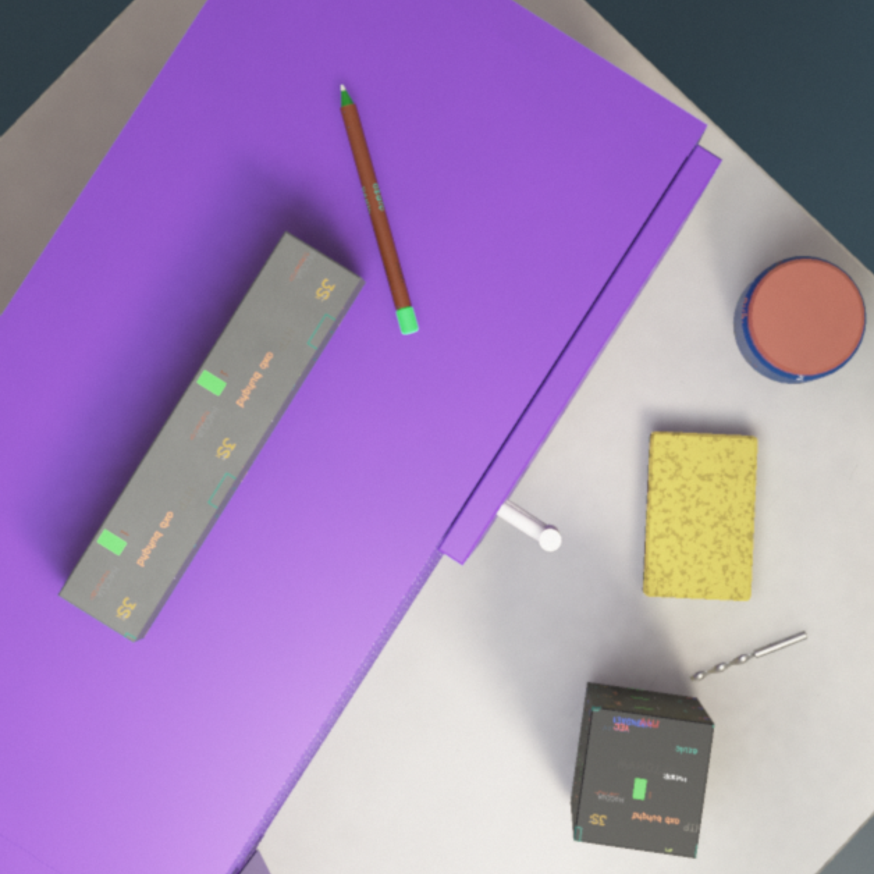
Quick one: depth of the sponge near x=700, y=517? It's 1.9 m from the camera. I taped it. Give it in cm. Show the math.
Distance from the camera ≈ 190.0 cm, as given
So the depth is 190.0 cm.
